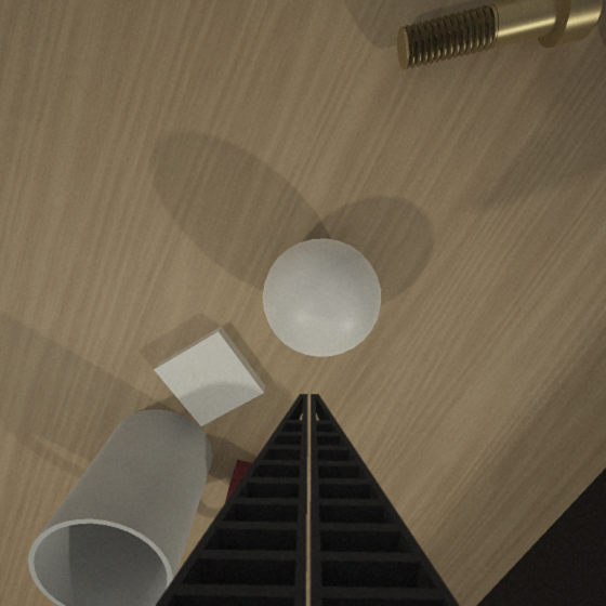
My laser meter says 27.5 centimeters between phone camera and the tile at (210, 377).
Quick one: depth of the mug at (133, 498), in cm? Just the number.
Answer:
22.2
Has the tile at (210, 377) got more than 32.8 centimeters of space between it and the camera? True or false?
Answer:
False.
